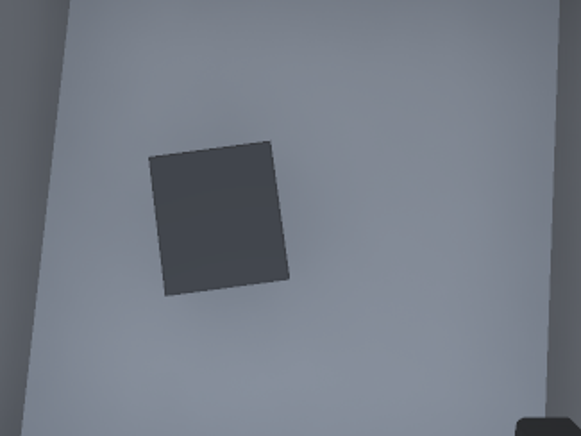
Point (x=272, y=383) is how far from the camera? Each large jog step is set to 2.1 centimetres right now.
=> Approximately 22.7 centimetres.
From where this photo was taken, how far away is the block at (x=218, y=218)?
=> Approximately 19.3 centimetres.
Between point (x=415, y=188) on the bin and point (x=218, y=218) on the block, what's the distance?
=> About 8.1 centimetres apart.
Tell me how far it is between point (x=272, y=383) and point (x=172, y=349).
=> 3.8 centimetres
